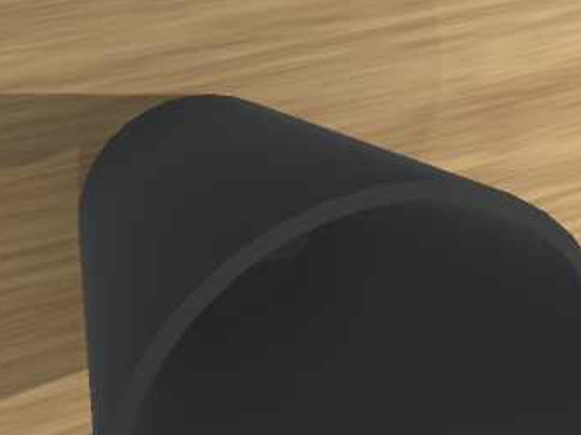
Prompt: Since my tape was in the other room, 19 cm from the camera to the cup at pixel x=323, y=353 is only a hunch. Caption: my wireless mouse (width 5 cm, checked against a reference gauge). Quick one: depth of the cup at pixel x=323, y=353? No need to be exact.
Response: 23 cm

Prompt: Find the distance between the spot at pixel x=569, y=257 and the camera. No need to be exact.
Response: 15 cm

